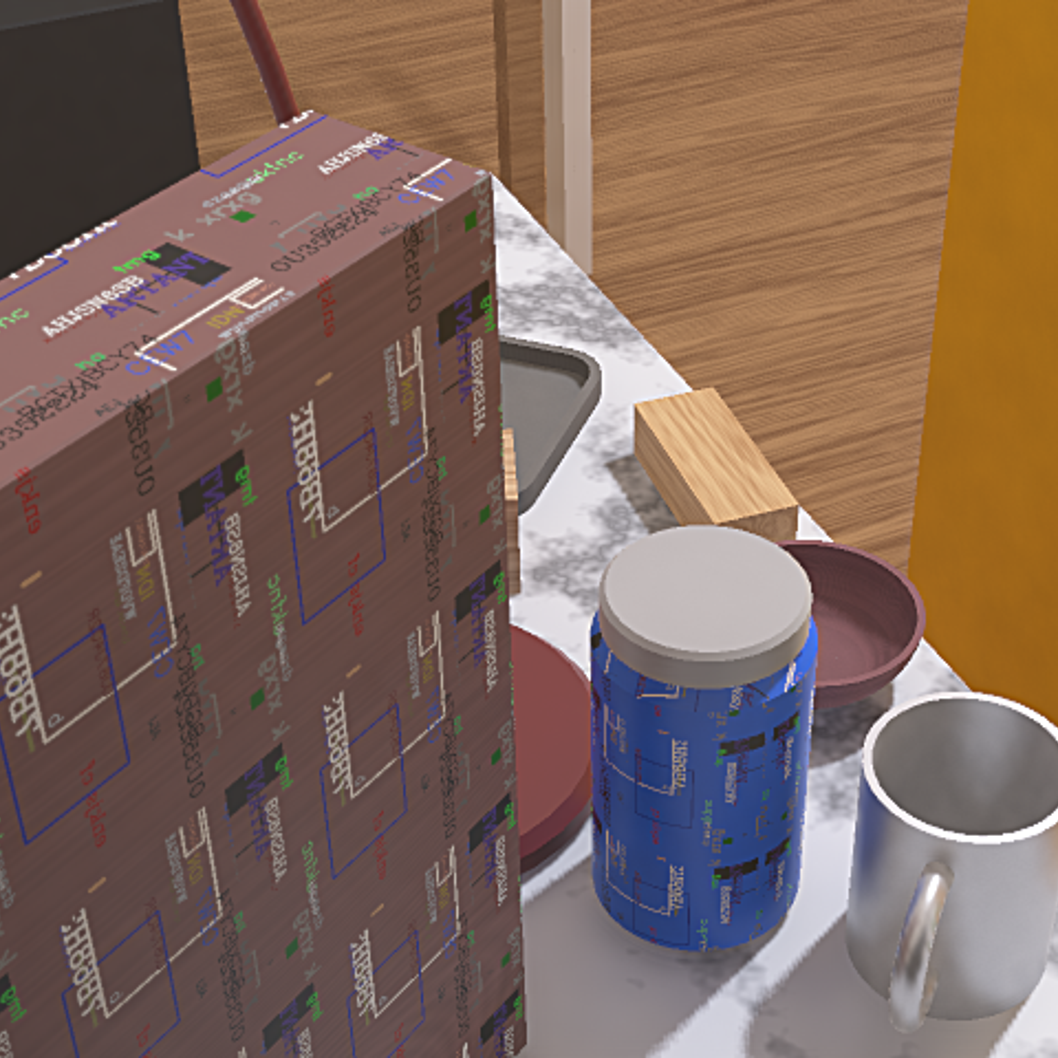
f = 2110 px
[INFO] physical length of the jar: 0.14m.
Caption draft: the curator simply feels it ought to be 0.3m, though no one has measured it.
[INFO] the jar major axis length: 0.14m.
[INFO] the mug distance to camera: 0.66m.
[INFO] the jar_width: 0.07m.
